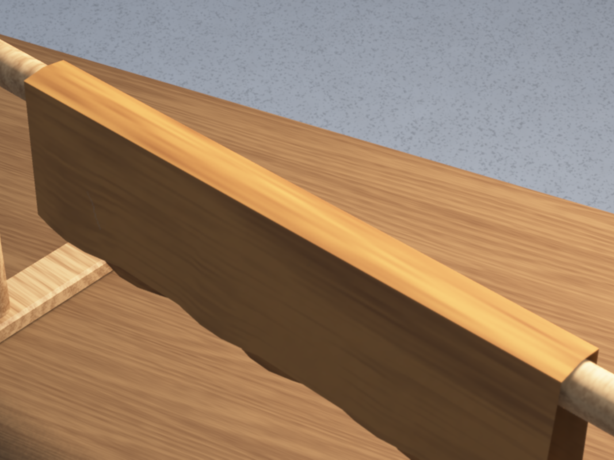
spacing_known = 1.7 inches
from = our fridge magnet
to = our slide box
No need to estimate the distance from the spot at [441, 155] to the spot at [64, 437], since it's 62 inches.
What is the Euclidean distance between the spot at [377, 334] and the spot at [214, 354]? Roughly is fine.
10 inches.
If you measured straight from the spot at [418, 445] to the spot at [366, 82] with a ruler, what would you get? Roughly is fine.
74 inches.
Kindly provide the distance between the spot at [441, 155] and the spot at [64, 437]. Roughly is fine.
62 inches.
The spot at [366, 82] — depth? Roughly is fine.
97 inches.
